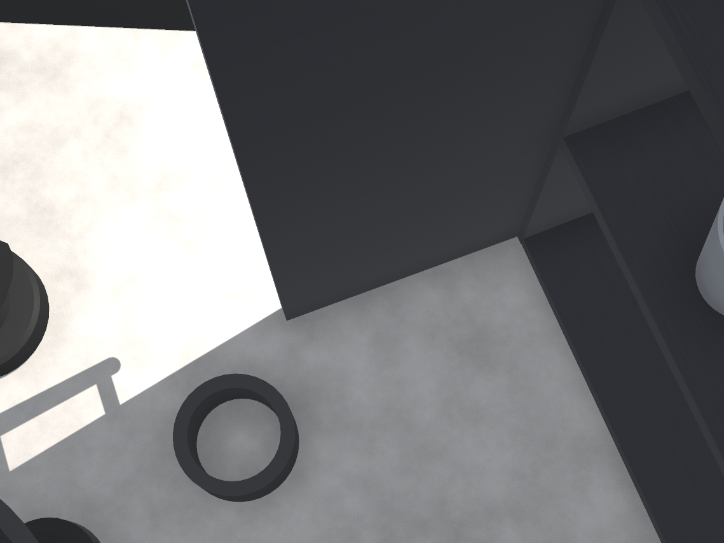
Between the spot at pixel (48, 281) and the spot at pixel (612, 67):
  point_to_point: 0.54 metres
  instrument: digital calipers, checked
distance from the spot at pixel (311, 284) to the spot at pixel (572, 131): 0.248 metres.
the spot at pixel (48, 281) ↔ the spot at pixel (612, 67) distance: 0.54 metres.
